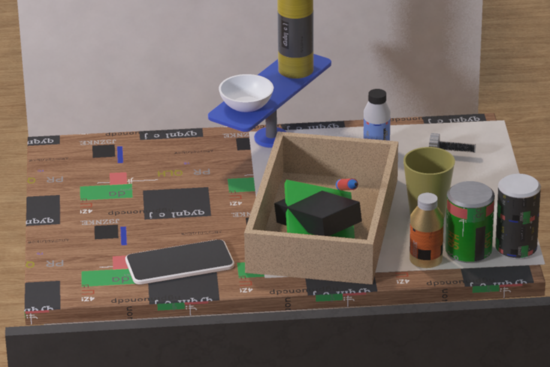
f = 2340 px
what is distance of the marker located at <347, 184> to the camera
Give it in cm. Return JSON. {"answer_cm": 369}
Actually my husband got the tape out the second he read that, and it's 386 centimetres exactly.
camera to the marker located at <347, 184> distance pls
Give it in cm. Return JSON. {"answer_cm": 386}
